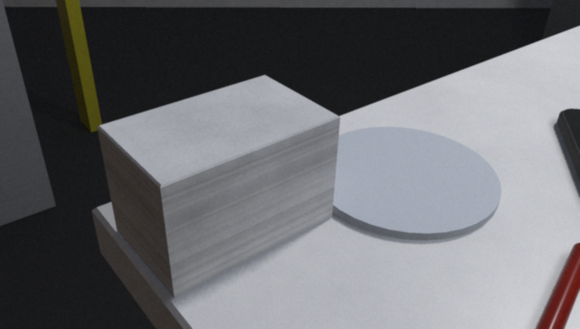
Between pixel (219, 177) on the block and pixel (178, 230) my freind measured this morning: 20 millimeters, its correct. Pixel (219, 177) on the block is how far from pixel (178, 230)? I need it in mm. 20
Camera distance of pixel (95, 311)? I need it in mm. 1102
